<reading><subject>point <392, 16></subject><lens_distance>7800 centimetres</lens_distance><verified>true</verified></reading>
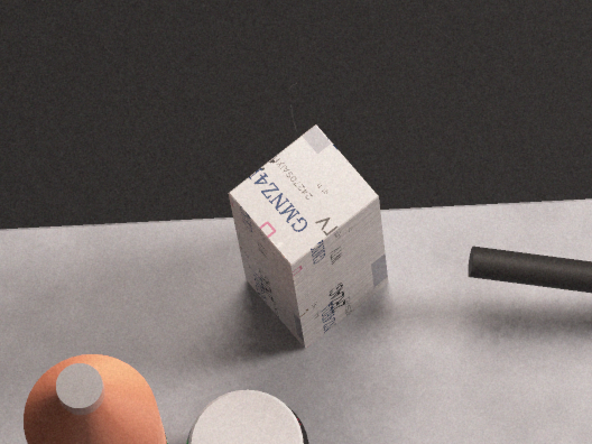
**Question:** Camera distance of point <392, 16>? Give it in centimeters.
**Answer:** It looks closer to 429 centimetres, so I'd double-check that 7800 centimetres.

